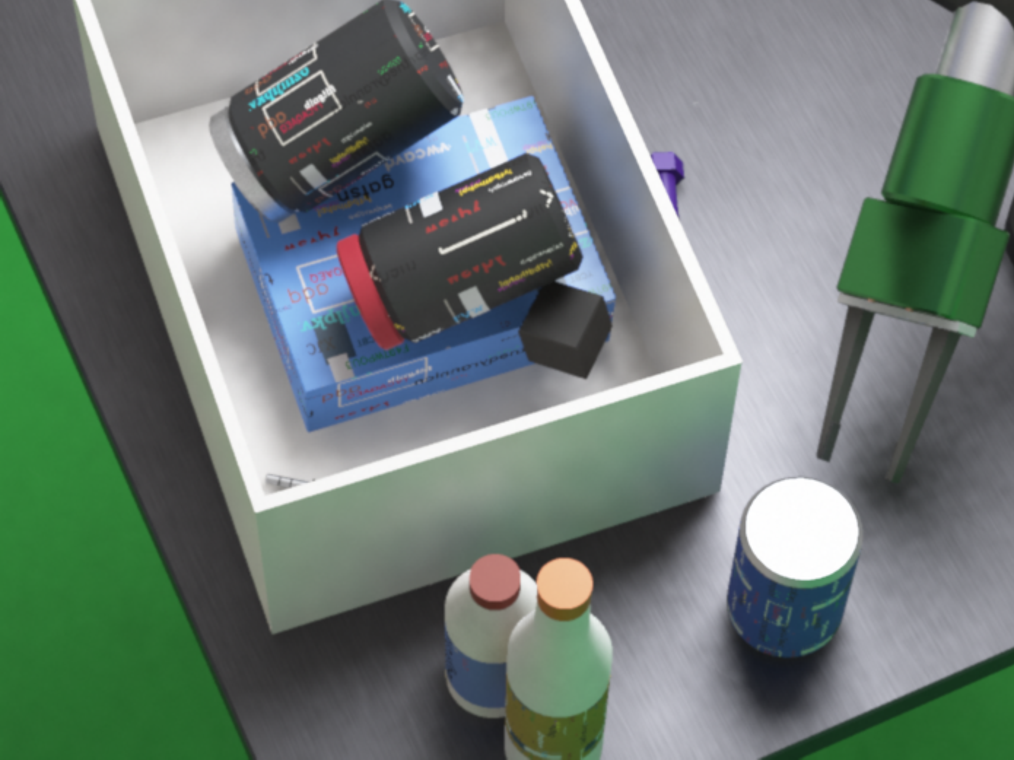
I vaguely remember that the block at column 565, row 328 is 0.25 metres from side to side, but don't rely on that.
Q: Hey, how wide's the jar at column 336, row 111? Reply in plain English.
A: That'd be about 0.09 metres.
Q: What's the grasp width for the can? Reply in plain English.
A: 0.07 metres, roughly.
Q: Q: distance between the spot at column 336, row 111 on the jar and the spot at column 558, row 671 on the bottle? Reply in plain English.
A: It's about 0.39 metres.
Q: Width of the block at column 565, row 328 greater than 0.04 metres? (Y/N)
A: Y
